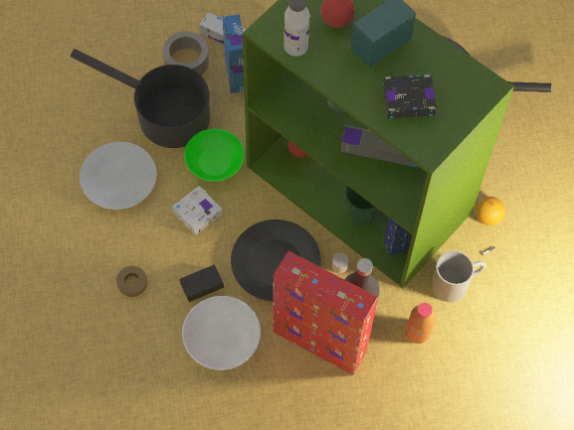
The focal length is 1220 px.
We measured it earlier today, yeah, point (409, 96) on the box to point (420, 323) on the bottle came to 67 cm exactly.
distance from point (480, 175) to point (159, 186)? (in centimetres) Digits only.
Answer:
92
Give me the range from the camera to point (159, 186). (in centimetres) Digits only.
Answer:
348
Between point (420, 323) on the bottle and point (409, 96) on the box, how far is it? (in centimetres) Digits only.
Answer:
67
